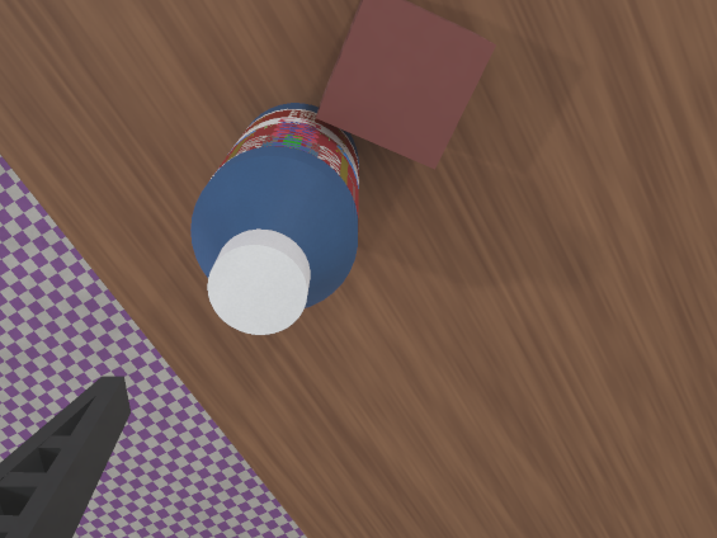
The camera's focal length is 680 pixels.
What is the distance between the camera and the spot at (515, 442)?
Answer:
Around 15.8 inches.
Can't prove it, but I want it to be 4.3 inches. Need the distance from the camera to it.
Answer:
15.8 inches, roughly.
